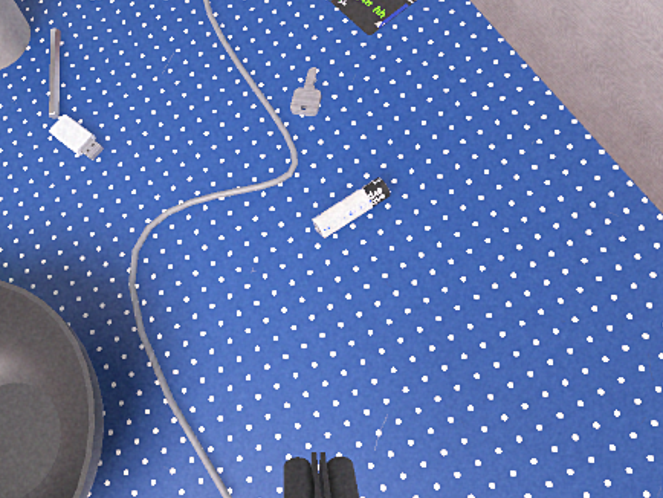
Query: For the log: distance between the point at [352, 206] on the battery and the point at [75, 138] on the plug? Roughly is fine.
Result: Approximately 21 cm
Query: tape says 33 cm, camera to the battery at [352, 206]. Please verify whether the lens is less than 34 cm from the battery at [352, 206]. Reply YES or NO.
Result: YES
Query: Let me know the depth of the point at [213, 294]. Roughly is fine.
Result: Approximately 33 cm
